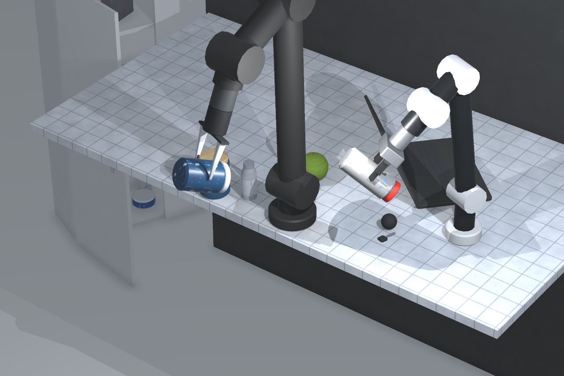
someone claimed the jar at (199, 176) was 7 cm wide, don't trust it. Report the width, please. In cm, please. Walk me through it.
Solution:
Distance from the camera ≈ 411.6 cm
Edge pixels: (200, 192), (202, 159)
Apparent span = sqrt((202 - 200)^2 + (192 - 159)^2) = 33 px
Focal length ≈ 1690 px
True span = distance from the camera * apparent span / focal length = 411.6 * 33 / 1690 = 8.0 cm
